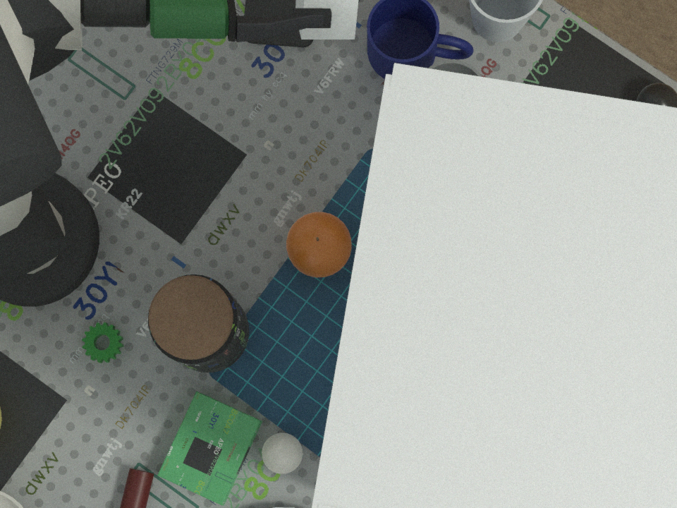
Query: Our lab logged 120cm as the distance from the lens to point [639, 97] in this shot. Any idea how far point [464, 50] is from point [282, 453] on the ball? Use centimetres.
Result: About 36cm
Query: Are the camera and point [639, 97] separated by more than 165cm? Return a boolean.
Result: False
